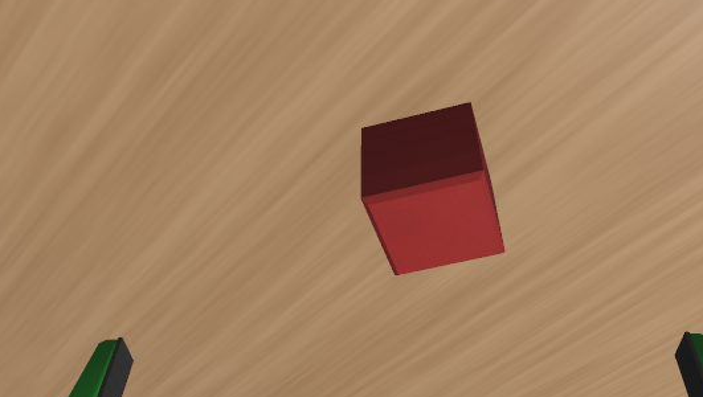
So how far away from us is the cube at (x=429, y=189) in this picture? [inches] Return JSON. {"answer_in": 5.8}
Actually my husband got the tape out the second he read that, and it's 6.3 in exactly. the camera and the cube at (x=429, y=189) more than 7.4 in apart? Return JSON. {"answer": false}
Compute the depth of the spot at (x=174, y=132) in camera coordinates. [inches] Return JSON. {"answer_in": 7.4}
